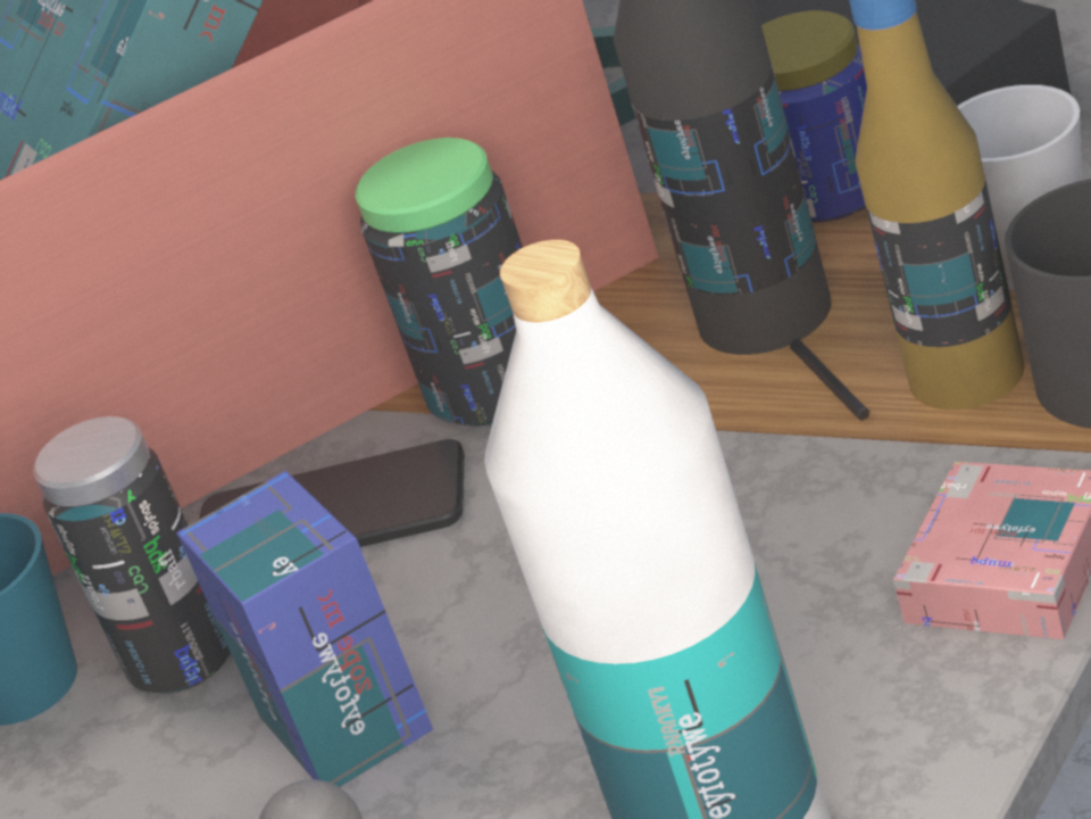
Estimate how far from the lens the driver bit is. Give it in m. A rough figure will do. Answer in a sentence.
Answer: The depth is 1.37 meters.
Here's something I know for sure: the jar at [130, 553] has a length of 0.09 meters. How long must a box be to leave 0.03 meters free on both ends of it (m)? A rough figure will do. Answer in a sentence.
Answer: That comes to 0.15 meters.
